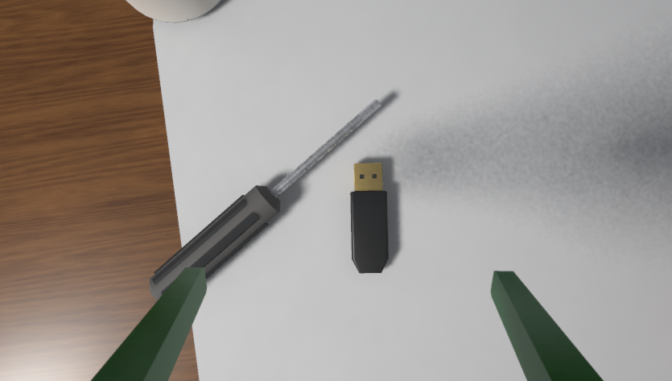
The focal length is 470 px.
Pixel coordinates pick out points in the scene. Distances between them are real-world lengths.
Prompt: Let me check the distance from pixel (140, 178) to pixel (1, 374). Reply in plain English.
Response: Straight-line distance, pixel (140, 178) to pixel (1, 374): 108 mm.

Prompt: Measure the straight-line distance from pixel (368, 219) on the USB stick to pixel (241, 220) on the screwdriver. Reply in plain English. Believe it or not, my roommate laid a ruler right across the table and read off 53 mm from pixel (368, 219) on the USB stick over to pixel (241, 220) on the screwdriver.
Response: Measured in 3D, the distance from pixel (368, 219) on the USB stick to pixel (241, 220) on the screwdriver is 53 mm.

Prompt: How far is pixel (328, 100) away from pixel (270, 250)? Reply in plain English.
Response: The segment joining pixel (328, 100) and pixel (270, 250) has a length of 71 mm.

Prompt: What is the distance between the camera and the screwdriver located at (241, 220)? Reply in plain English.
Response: The depth of the screwdriver located at (241, 220) is 190 mm.

